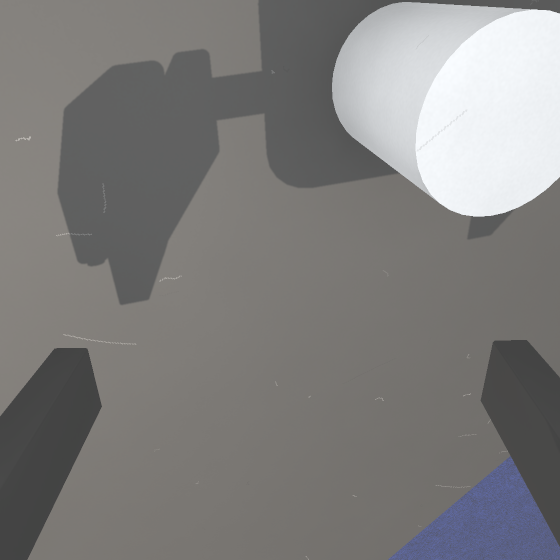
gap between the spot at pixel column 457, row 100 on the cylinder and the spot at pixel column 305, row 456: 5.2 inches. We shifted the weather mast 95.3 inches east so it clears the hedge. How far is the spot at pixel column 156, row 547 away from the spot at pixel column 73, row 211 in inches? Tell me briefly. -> Straight line: 5.2 inches.
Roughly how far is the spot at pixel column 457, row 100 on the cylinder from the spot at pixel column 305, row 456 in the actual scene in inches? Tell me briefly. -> 5.2 inches
